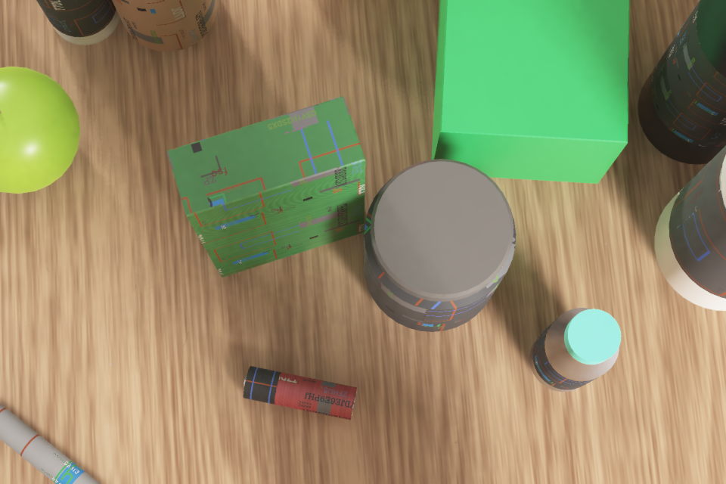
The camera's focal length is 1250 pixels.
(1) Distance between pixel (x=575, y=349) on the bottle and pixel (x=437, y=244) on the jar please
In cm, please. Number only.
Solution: 9.7
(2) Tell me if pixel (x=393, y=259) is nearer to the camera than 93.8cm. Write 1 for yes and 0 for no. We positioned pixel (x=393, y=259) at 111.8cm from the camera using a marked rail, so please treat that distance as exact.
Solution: 0
